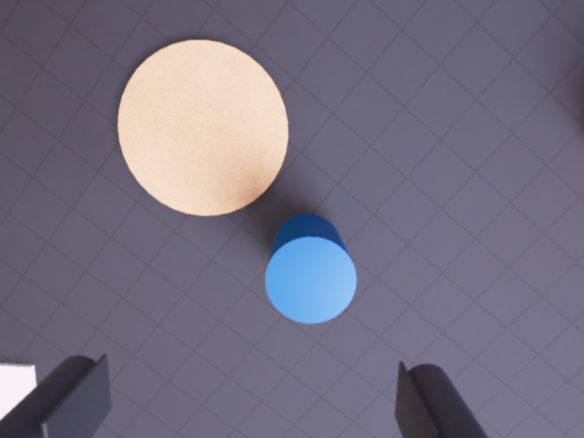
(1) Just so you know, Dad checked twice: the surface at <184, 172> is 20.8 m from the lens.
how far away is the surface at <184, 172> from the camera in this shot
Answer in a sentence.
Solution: I think there's been a mix-up: it looks like 20.8 centimeters, not 20.8 m.
